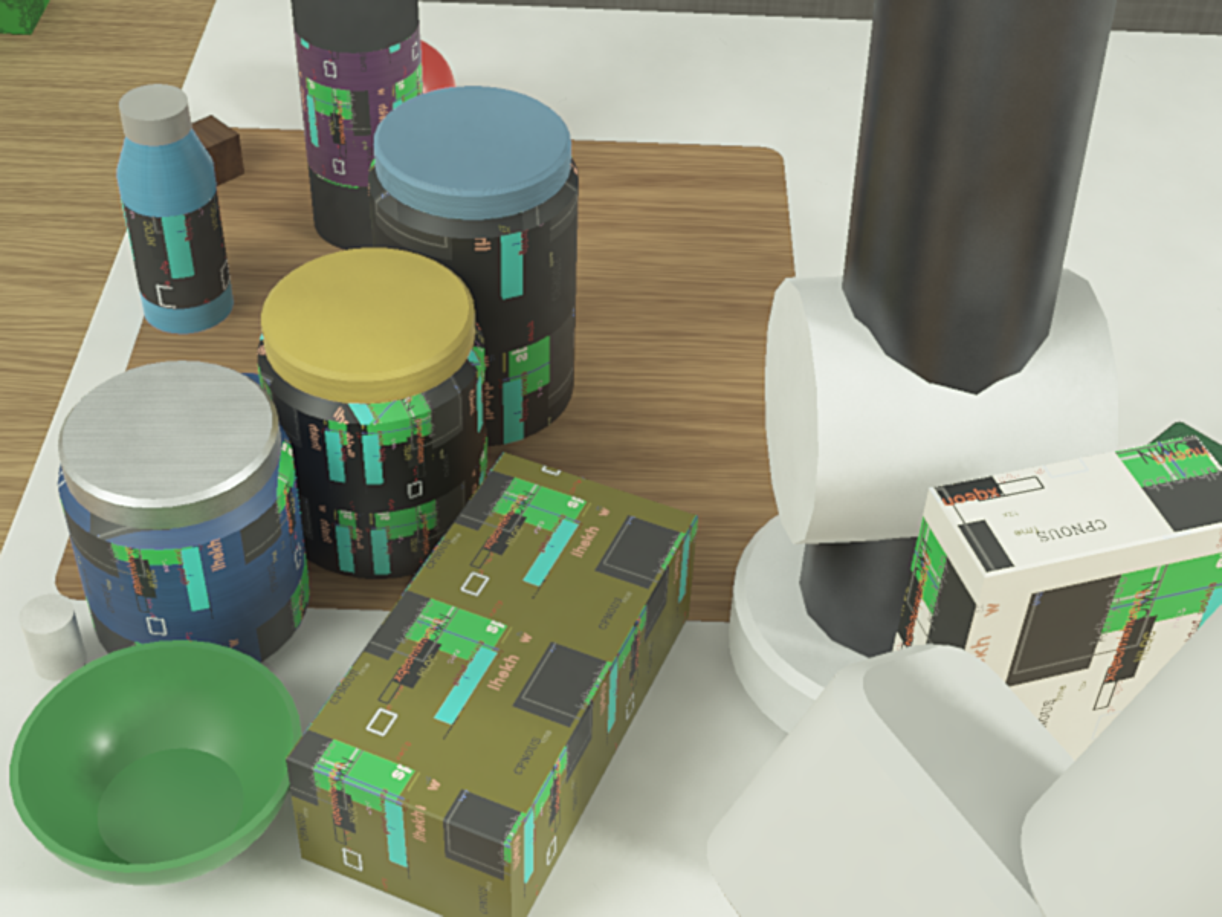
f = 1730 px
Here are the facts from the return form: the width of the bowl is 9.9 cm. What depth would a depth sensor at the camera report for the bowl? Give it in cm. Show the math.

True size ≈ 9.9 cm (given)
Endpoints: (27, 828), (291, 696)
Size in pixels = √((291 - 27)² + (828 - 696)²) = 295 px
Depth = focal length × true size / size in pixels = 1730 × 9.9 / 295 = 58.1 cm
